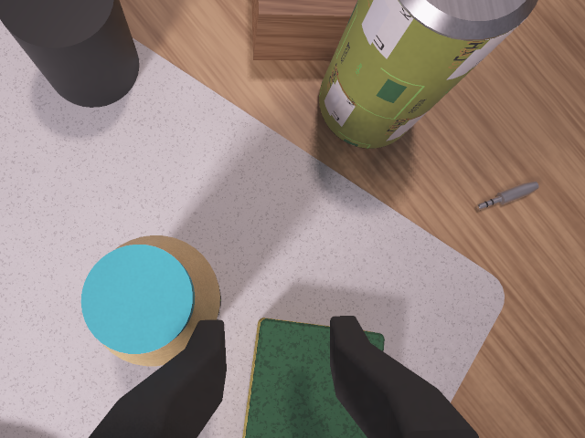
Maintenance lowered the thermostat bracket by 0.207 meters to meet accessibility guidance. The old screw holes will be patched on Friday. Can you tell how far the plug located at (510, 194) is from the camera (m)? approx. 0.303 meters
